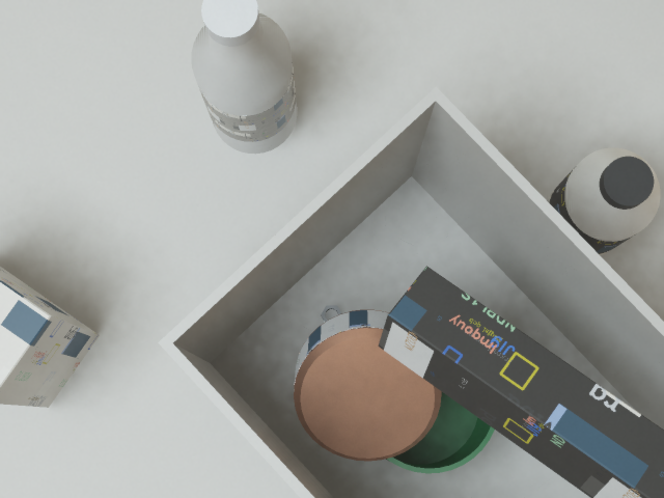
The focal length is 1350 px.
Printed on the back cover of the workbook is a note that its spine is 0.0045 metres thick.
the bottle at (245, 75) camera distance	0.773 metres.
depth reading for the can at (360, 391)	0.769 metres.
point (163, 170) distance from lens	0.936 metres.
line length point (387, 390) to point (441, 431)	0.149 metres.
